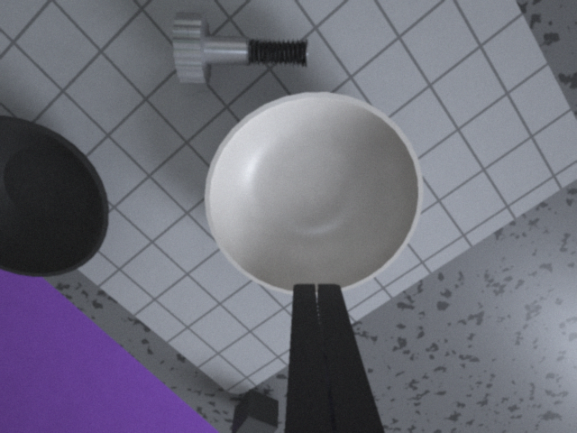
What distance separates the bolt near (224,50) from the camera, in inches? ~8.7 in
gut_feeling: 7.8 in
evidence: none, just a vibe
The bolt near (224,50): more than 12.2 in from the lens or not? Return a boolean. false
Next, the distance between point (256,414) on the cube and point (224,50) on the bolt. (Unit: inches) ~11.4 in
